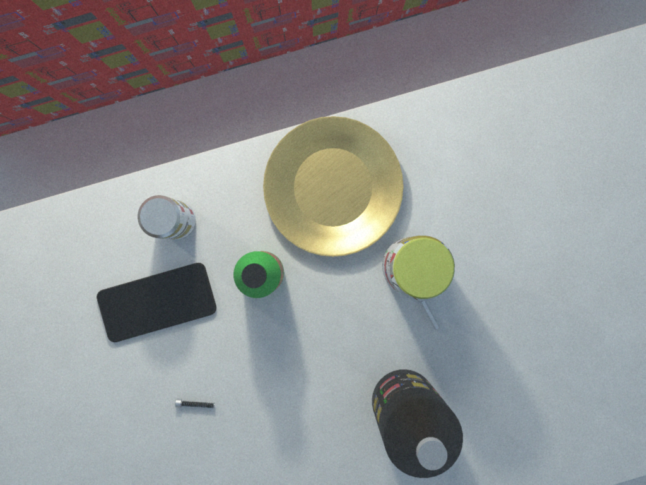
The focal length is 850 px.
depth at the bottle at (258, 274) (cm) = 102.8
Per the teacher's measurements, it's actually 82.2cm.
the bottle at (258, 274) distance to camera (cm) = 82.2
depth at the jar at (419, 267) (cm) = 82.1
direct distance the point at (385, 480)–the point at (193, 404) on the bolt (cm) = 22.7
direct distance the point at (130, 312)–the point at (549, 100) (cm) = 51.7
